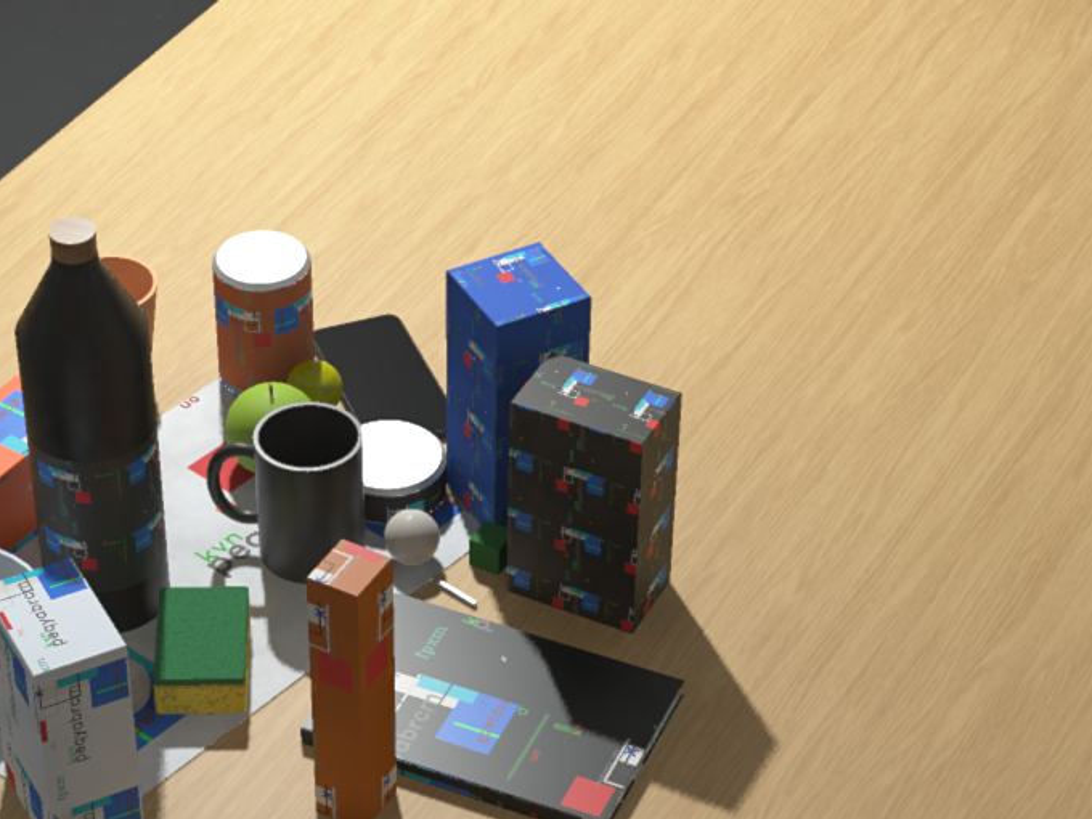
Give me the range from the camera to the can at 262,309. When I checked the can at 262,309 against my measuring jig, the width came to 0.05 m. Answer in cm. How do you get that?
True span ≈ 5.0 cm, as given
Edge pixels: (215, 315), (313, 309)
Span in pixels = √((313 - 215)² + (315 - 309)²) = 98 px
Focal length ≈ 3050 px
Depth = focal length × true span / span in pixels = 3050 × 5.0 / 98 = 155.6 cm
